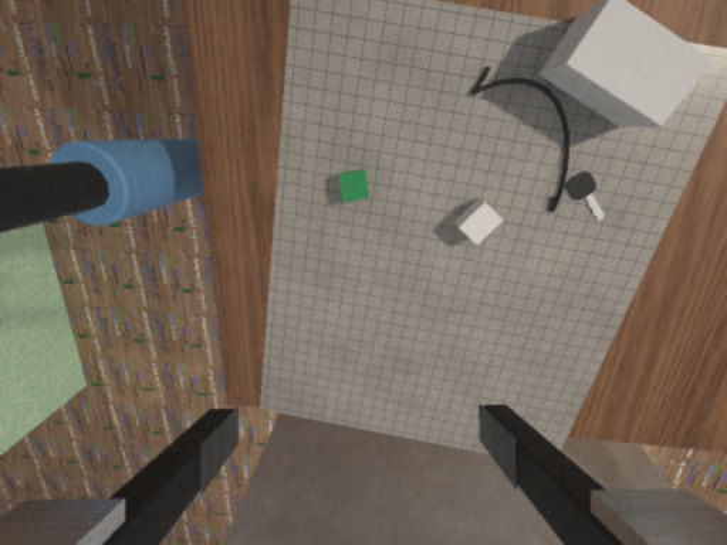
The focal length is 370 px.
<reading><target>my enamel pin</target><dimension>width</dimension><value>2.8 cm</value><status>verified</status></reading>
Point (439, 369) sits 46.8 cm from the camera.
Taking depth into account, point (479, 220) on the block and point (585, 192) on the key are 11.3 cm apart.
